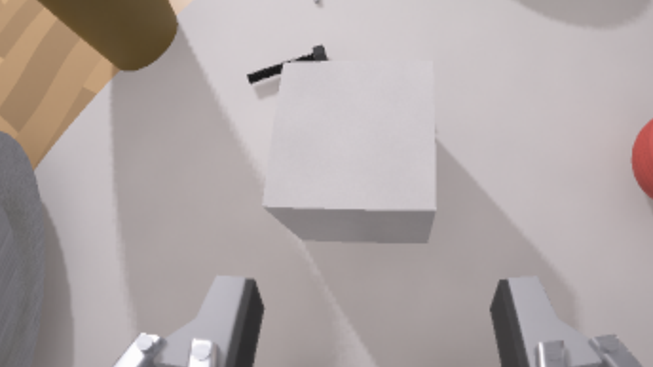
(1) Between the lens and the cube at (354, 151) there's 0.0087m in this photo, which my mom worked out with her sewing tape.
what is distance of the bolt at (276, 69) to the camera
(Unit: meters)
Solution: Around 0.209m.
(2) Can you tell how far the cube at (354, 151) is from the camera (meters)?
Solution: That 0.0087m doesn't fit this picture. I'd estimate 0.135m.
